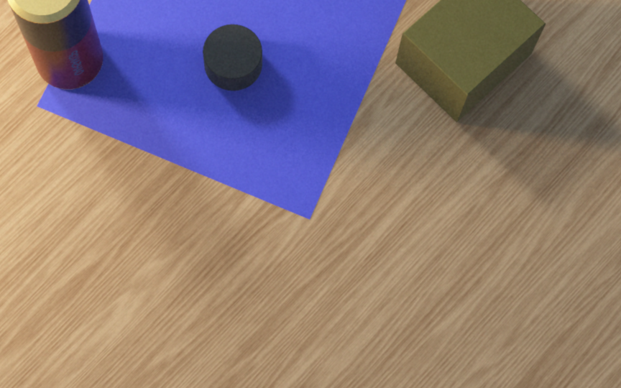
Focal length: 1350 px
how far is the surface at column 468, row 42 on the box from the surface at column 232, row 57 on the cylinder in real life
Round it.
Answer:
18 centimetres
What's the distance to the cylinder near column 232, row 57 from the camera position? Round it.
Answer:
104 centimetres
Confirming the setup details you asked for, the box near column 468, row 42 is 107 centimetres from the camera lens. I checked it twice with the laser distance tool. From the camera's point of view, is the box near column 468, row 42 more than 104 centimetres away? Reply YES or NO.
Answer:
YES
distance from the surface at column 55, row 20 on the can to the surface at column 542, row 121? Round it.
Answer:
41 centimetres
